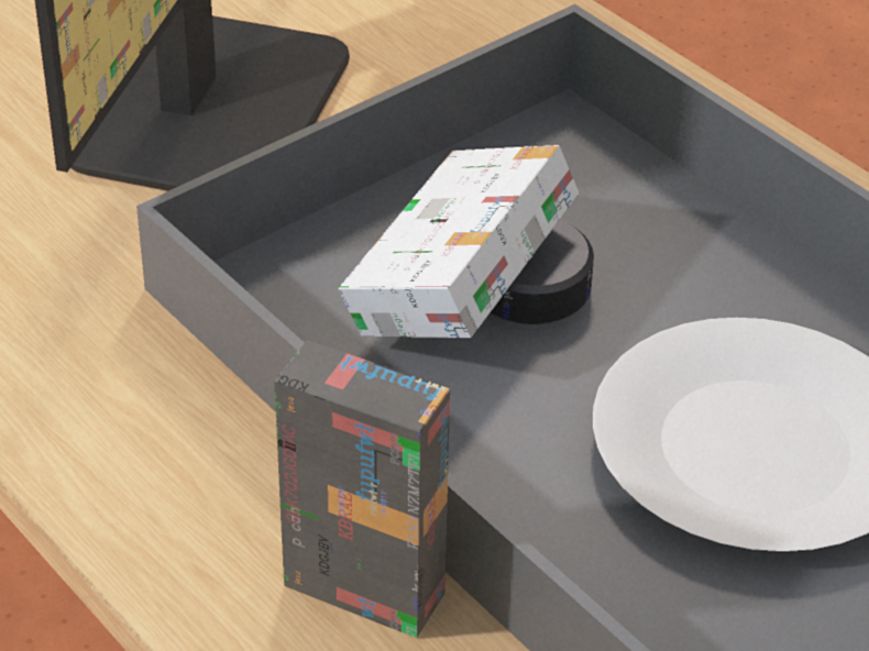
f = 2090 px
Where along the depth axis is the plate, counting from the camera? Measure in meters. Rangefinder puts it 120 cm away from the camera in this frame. 1.2 meters
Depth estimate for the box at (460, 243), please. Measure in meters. 1.22 meters
